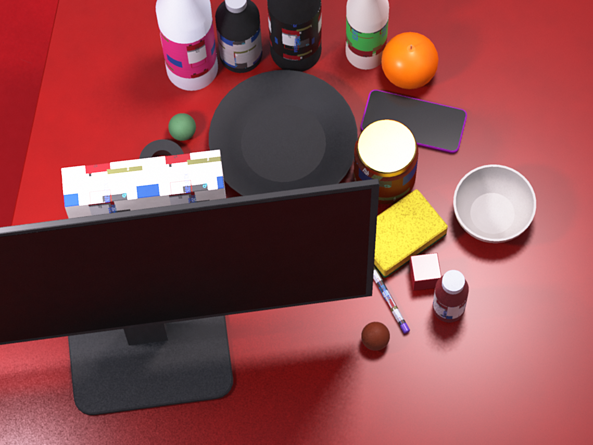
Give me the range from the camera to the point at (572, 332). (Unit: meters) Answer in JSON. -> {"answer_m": 2.62}
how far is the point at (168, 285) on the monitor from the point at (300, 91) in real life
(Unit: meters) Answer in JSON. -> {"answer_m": 0.48}
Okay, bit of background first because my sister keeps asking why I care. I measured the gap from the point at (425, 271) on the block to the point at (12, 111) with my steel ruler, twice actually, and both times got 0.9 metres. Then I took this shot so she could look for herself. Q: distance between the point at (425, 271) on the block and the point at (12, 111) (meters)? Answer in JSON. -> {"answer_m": 0.9}
